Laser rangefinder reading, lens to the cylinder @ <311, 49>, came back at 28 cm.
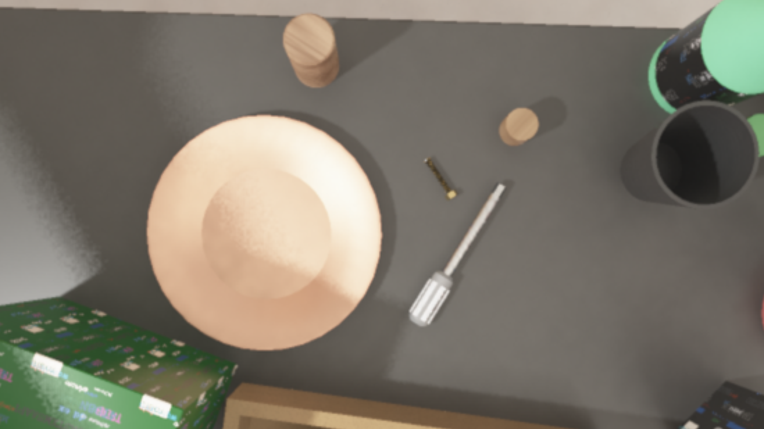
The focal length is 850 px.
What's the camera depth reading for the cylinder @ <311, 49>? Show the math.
Depth ≈ 28.0 cm, as given
No estimate is needed, so the answer is 28.0 cm.
